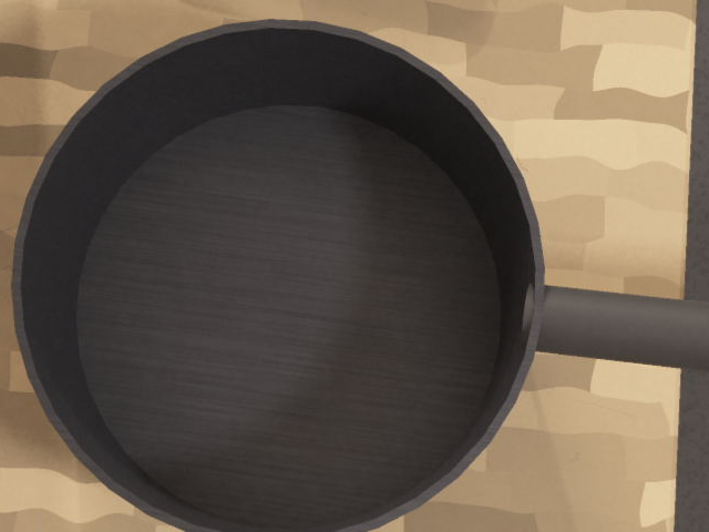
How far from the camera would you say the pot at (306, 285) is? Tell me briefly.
Depth: 606mm.
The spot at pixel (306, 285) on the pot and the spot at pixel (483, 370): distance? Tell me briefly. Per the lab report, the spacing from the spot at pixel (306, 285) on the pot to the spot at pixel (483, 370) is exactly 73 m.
Roughly 73mm. The 73 m figure must have the wrong number or unit.
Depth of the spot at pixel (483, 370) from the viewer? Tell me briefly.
Approximately 601mm.
